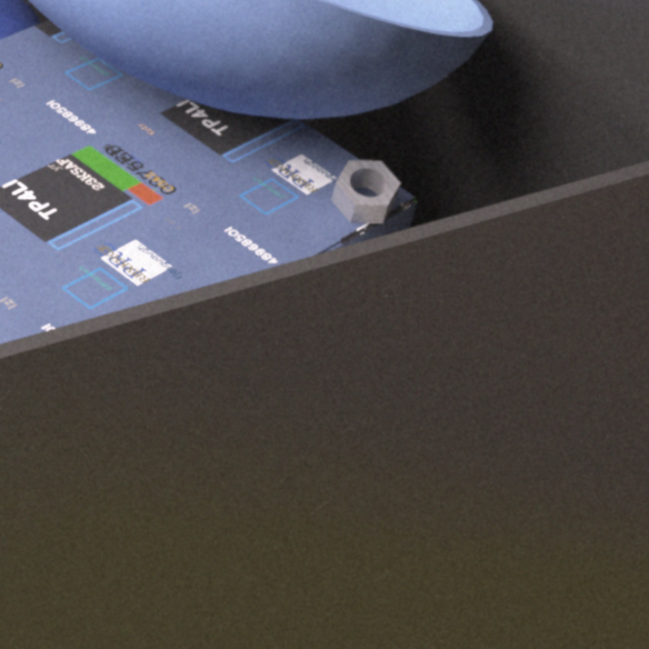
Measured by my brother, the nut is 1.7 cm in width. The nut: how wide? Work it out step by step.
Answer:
Actual size ≈ 1.7 cm (from the question)
No estimate is needed, so the answer is 1.7 cm.
